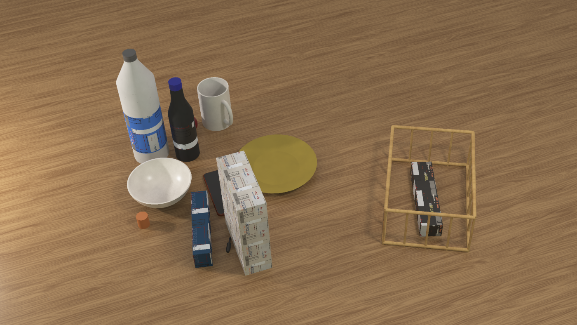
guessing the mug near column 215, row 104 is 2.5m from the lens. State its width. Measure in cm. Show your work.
Depth ≈ 195.9 cm
Edges: (199, 106), (230, 101)
Size in the image = √((230 − 199)² + (106 − 101)²) = 31 px
Focal length ≈ 790 px
Physical size = depth × size in the image ÷ focal length = 195.9 × 31 ÷ 790 = 7.7 cm
